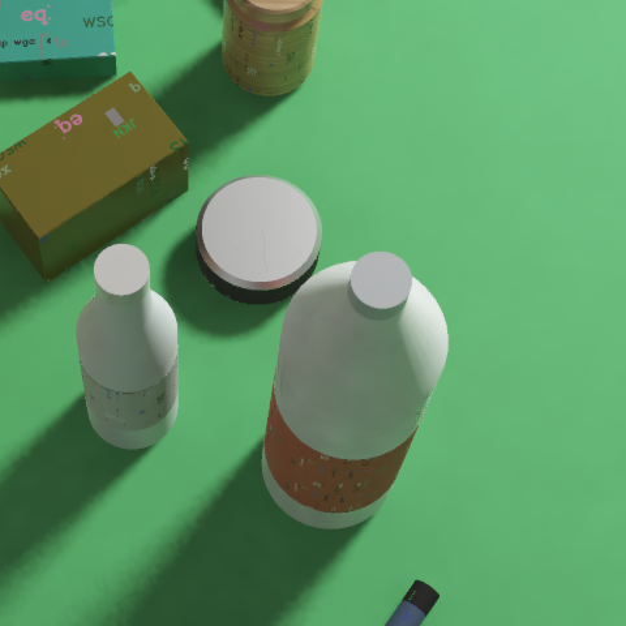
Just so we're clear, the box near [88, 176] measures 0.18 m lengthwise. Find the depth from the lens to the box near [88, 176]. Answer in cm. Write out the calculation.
Real size ~ 18.0 cm (your figure)
Edges: (5, 229), (170, 121)
Apparent size = sqrt((170 - 5)**2 + (229 - 121)**2) = 197 px
Focal length ~ 1700 px
Distance = focal length * real size / apparent size = 1700 * 18.0 / 197 = 155.3 cm
